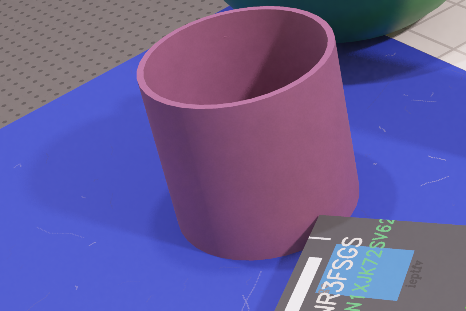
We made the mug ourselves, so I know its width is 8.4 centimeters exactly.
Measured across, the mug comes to 8.4 centimeters.
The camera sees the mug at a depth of 43 centimeters.
